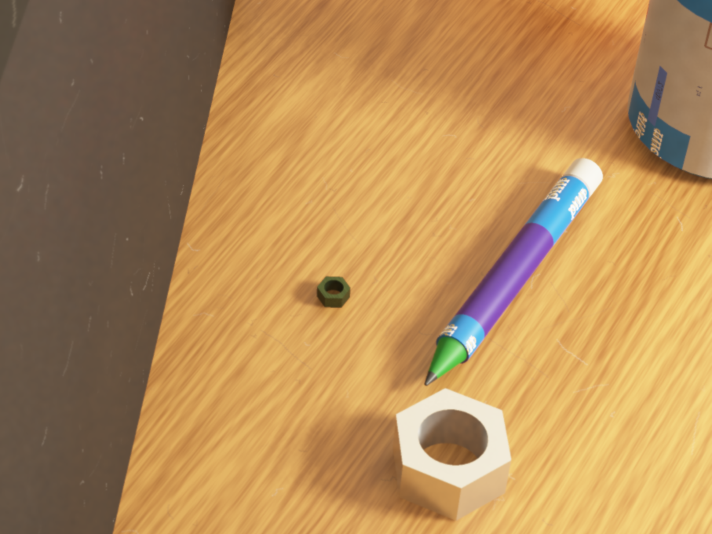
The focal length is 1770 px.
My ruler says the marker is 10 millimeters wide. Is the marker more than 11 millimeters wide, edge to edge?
no
